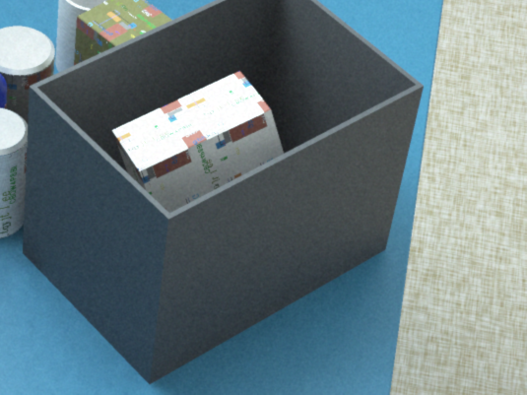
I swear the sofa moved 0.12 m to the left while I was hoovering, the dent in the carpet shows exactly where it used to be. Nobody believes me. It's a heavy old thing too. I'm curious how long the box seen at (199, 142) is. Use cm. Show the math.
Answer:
Distance ≈ 172.7 cm
Edge pixels: (131, 176), (270, 111)
Span in pixels = √((270 − 131)² + (176 − 111)²) = 153 px
Focal length ≈ 1930 px
Real span = distance × span in pixels ÷ focal length = 172.7 × 153 ÷ 1930 = 13.7 cm
